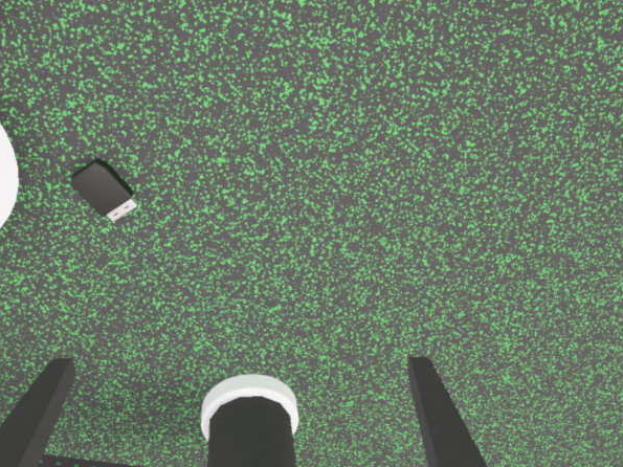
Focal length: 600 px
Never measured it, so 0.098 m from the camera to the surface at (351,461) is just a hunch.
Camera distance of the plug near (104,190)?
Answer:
approximately 0.421 m
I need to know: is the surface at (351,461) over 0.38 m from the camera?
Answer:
yes
